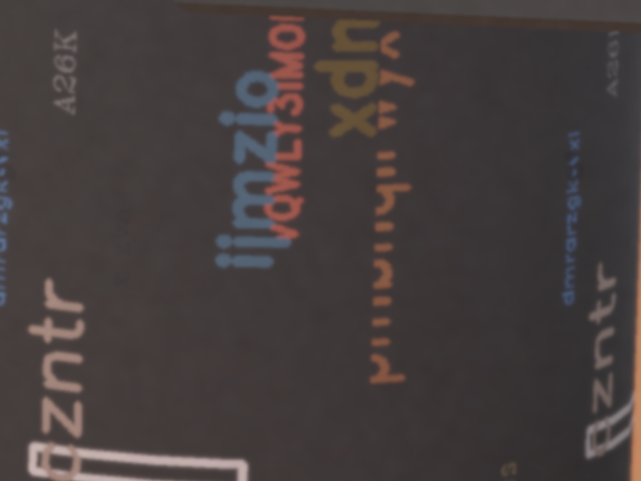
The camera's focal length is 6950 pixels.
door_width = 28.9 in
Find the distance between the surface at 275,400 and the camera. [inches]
~29.3 in
